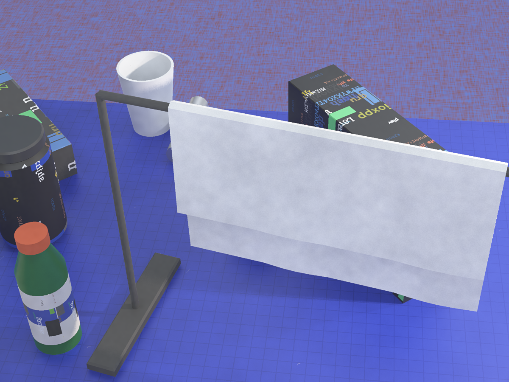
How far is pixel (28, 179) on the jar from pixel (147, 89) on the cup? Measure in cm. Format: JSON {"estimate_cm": 22.4}
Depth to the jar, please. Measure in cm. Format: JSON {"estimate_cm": 91.2}
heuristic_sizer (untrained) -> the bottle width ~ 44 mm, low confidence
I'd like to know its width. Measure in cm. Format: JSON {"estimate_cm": 4.7}
